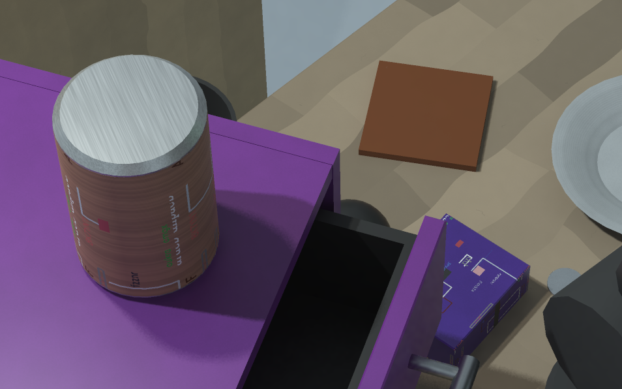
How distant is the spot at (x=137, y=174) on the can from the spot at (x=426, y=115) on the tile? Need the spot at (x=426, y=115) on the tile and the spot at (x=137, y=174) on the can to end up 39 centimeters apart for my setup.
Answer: 47 centimeters
